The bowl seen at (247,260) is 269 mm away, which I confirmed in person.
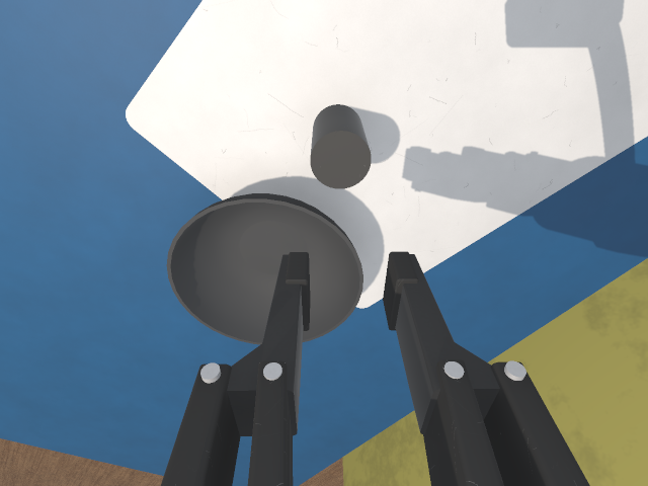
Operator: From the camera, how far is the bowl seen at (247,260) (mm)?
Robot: 269 mm
